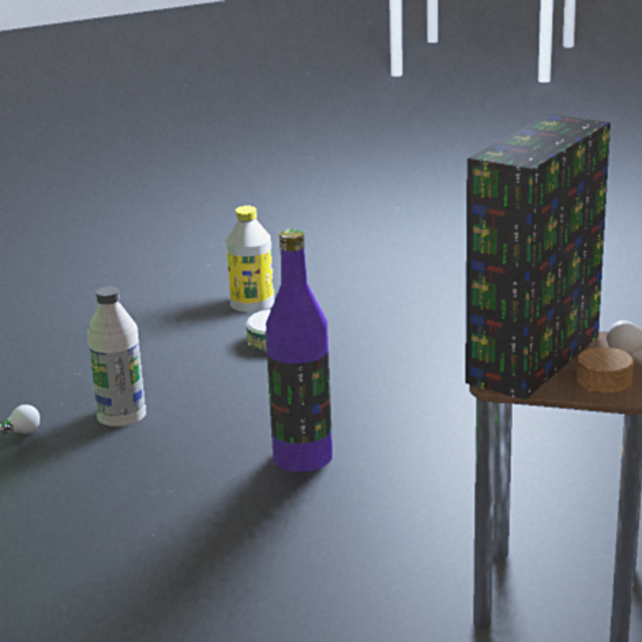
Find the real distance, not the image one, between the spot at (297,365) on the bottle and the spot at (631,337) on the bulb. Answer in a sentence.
My estimate is 0.45 meters.

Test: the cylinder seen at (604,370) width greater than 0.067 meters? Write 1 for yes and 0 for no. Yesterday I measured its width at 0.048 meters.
0

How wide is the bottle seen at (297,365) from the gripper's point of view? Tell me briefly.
0.072 meters wide.

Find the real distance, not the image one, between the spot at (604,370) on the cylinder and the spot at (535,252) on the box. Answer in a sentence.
I get 0.134 meters.

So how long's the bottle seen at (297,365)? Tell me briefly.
0.3 meters.

